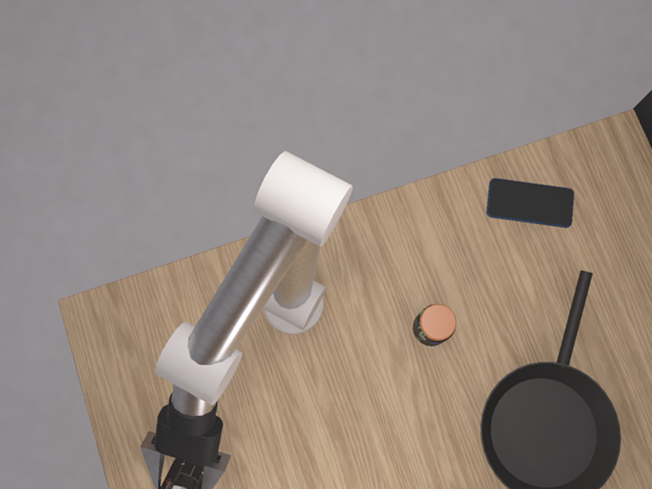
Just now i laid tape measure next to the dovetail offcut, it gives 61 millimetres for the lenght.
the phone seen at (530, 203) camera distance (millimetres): 1424
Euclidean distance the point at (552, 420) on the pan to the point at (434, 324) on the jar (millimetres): 283
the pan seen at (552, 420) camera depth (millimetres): 1341
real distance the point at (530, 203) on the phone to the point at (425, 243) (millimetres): 210
